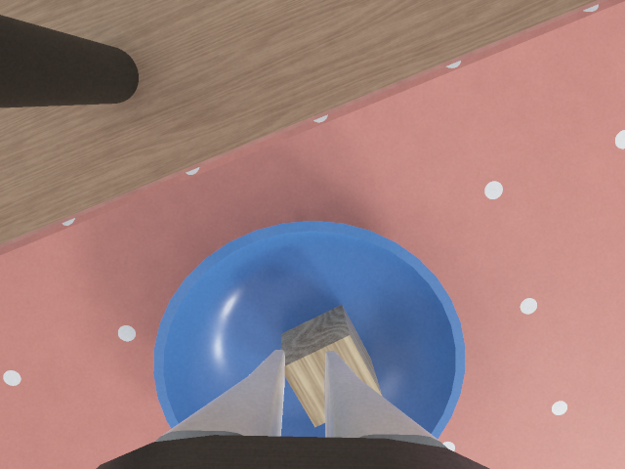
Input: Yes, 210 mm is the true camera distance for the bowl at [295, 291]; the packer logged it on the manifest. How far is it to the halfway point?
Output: 105 mm
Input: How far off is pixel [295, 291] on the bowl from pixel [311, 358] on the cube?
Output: 33 mm
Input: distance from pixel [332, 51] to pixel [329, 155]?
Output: 896 mm
